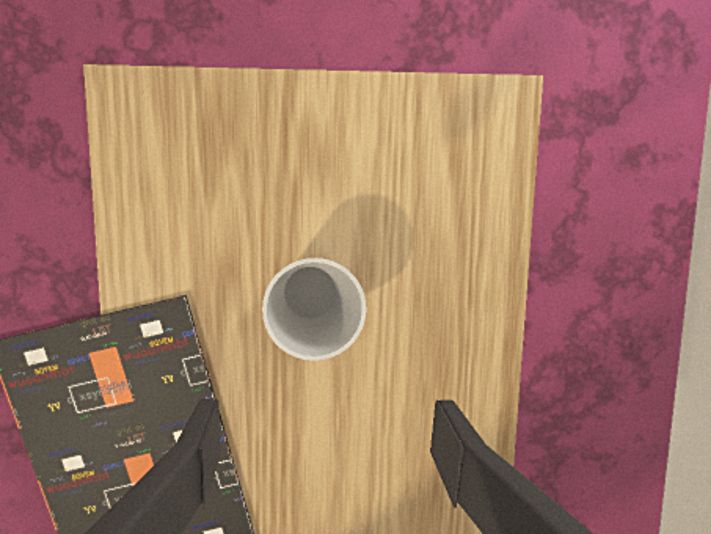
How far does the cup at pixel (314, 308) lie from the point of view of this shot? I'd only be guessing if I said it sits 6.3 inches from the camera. 16.4 inches.
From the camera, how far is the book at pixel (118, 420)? 15.6 inches.
